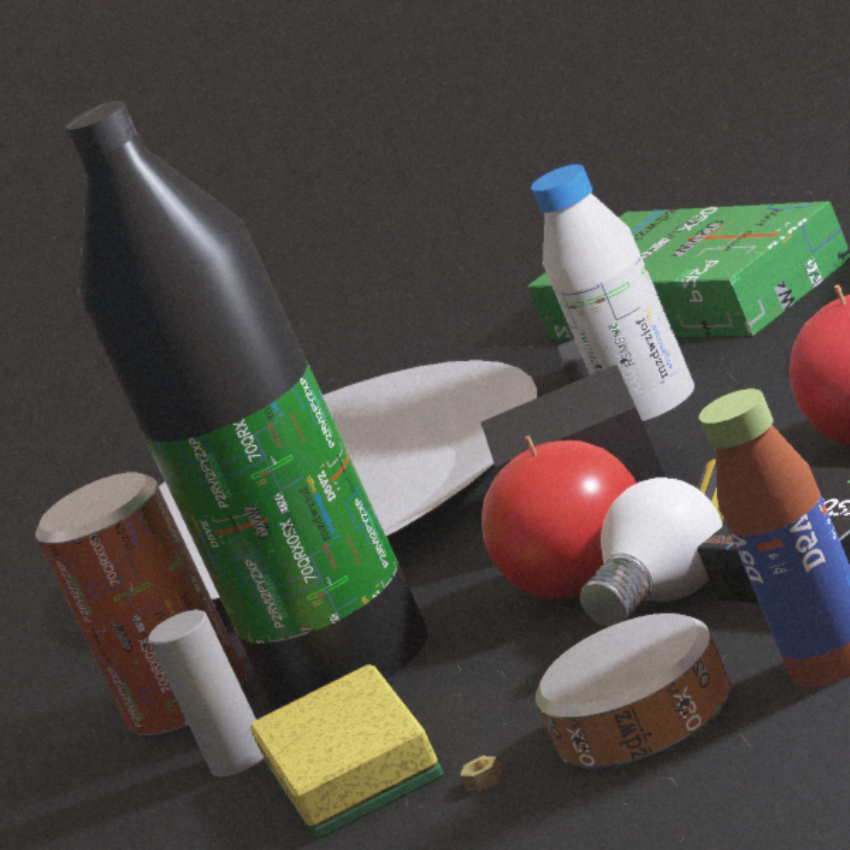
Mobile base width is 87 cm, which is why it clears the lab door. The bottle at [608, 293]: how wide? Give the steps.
Distance ≈ 221.2 cm
Endpoints: (562, 311), (647, 275)
Size in pixels = √((647 - 562)² + (311 - 275)²) = 92 px
Focal length ≈ 4130 px
True size = distance · size in pixels / focal length = 221.2 · 92 / 4130 = 4.9 cm
